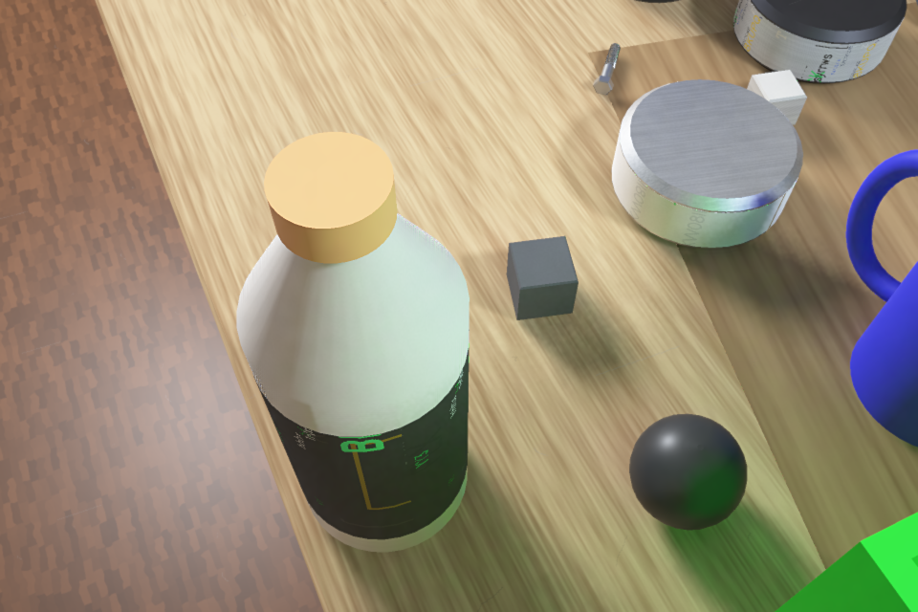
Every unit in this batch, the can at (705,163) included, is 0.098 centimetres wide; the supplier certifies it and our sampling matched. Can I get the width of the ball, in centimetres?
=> 4.1 centimetres.
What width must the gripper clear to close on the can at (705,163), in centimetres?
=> About 8.1 centimetres, going by the photo. Is 0.098 centimetres a typo?
